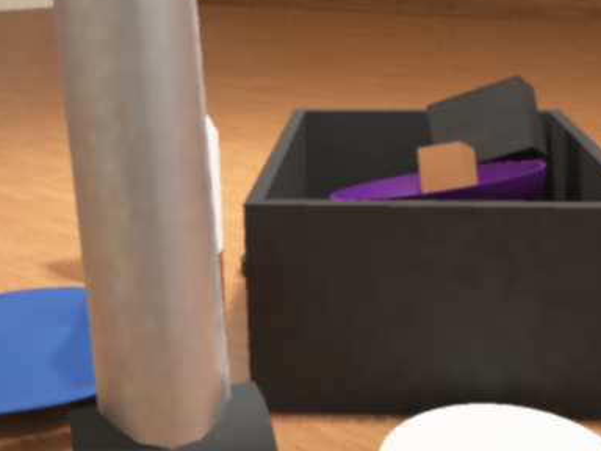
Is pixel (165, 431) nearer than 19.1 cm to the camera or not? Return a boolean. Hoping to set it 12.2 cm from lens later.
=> False
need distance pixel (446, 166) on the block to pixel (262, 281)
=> About 25.9 cm.
